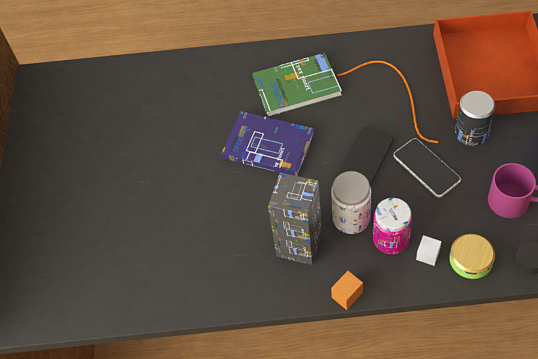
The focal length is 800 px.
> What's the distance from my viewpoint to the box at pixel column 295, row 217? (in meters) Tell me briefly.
Looks like 1.45 m.
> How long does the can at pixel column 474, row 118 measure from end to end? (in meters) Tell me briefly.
Maybe 0.12 m.
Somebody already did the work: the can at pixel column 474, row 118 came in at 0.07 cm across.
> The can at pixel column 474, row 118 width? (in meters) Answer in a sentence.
About 0.07 m, going by the photo. Is 0.07 cm a typo?
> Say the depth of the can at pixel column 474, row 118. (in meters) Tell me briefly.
1.65 m, roughly.
